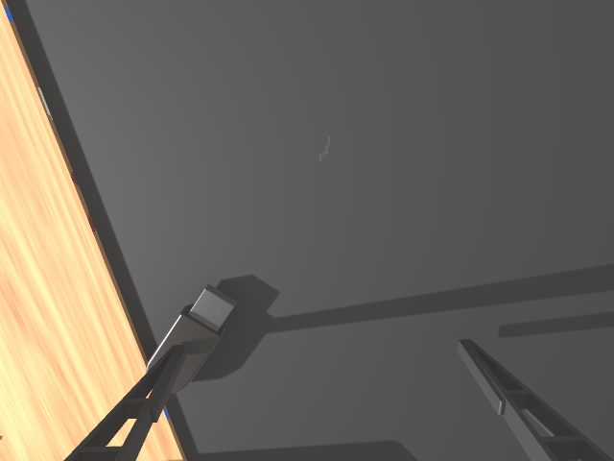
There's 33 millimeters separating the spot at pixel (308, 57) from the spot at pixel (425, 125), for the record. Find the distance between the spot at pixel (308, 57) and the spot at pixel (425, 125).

33 millimeters.

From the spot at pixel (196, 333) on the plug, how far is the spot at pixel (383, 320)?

52 millimeters.

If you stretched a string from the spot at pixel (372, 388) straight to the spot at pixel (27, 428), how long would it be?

105 millimeters.

